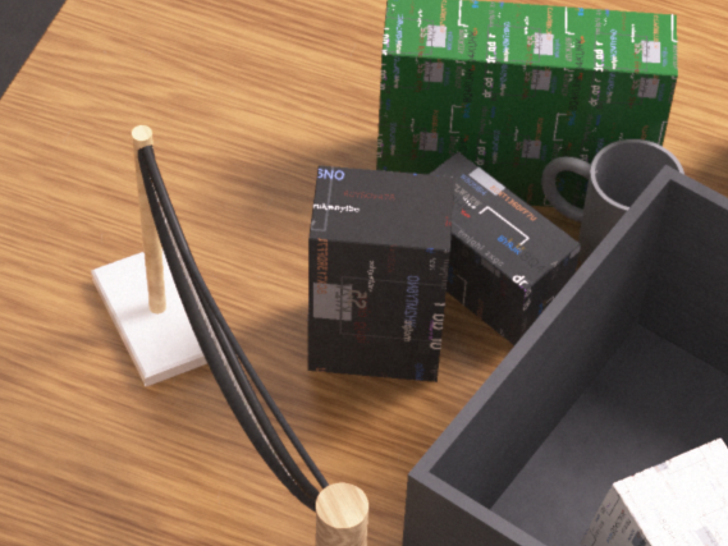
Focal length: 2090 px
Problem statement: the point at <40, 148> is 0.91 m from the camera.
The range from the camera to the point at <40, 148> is 0.91 m.
